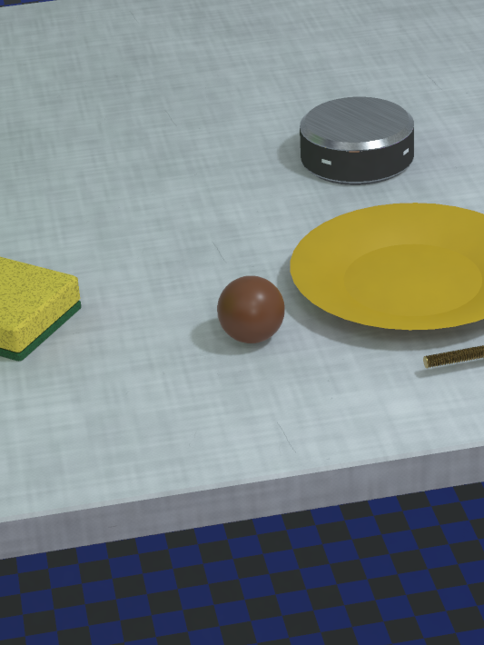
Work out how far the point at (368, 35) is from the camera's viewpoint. About 144.3 centimetres.
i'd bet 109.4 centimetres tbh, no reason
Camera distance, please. About 144.3 centimetres.
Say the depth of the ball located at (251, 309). About 101.8 centimetres.
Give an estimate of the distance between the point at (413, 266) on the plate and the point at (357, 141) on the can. About 13.4 centimetres.
